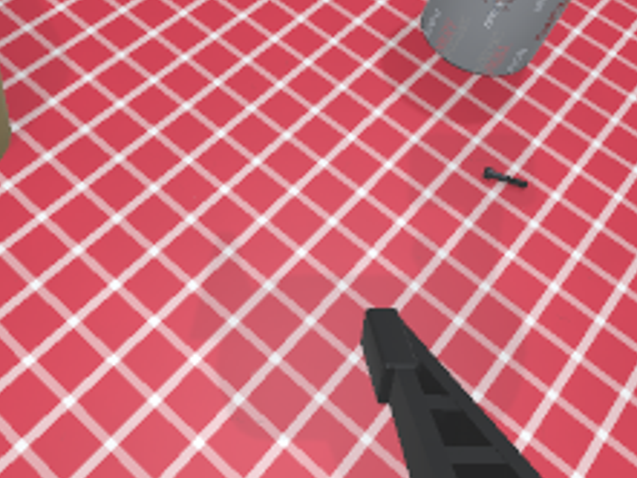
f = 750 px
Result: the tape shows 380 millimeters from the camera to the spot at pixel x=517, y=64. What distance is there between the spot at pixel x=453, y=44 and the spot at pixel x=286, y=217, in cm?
12.9

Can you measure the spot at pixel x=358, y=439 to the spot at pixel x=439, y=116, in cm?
16.3

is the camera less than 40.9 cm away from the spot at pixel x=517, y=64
yes

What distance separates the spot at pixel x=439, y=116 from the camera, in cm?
36.6

